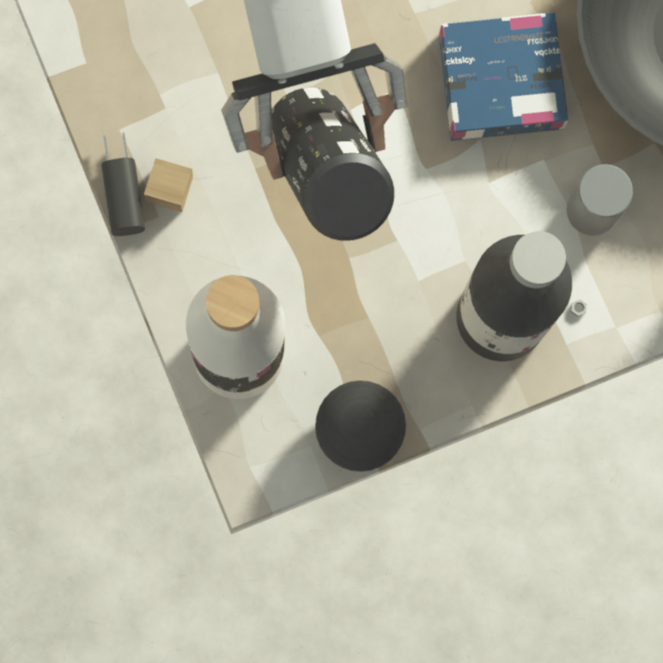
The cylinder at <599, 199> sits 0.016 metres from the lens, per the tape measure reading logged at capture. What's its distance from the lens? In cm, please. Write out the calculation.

0.016 metres can't be right, so I'll go by the picture.
Real size ≈ 3.3 cm
Opposite edges: (577, 186), (621, 213)
Size in pixels = √((621 - 577)² + (213 - 186)²) = 52 px
Focal length ≈ 2440 px
Distance = focal length · real size / size in pixels = 2440 · 3.3 / 52 = 154.8 cm
